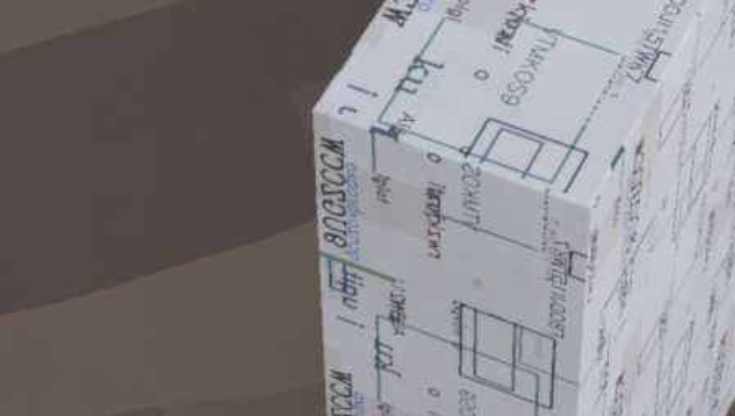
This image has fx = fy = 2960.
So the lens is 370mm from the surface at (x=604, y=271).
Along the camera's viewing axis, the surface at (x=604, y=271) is 370mm out.
